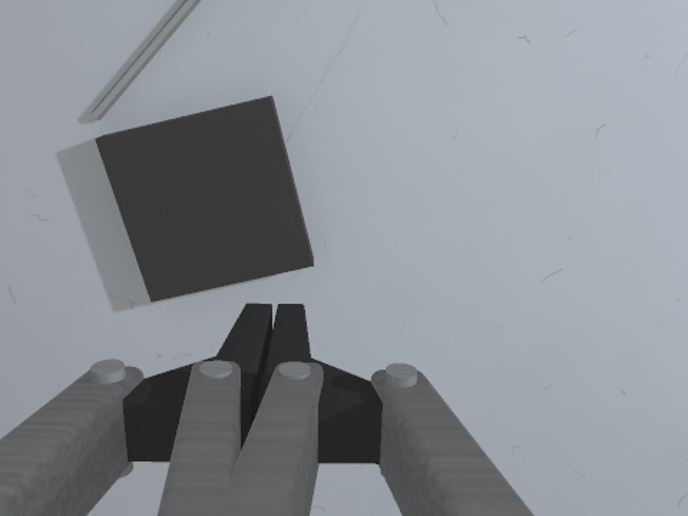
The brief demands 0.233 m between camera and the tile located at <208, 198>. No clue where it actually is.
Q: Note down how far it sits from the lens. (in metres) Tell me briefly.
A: It's 0.204 m away.
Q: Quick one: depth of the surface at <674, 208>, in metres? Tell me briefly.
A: About 0.216 m from the camera.
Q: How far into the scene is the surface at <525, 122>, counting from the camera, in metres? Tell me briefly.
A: Around 0.207 m.
